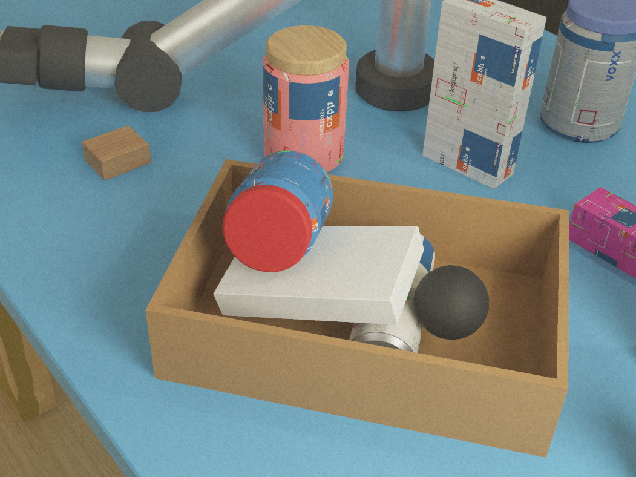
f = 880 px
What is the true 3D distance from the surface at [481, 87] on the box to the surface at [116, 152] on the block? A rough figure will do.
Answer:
37 cm
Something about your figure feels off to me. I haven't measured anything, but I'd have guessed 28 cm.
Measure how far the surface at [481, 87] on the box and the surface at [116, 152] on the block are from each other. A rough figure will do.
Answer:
37 cm
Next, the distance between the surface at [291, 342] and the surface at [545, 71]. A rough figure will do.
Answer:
61 cm
